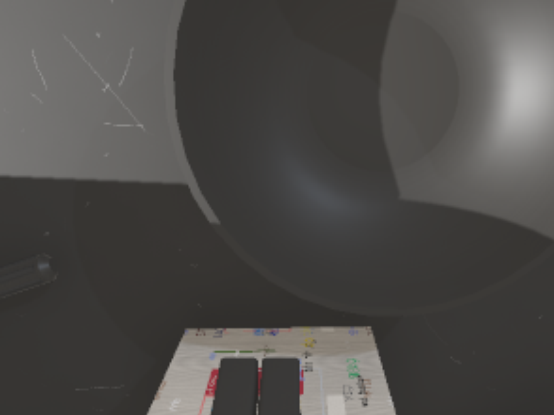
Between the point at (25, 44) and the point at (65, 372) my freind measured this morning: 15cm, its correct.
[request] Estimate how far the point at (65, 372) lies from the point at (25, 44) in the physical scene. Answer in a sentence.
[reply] It comes to 15cm.
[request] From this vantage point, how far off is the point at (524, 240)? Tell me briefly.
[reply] 18.8cm.
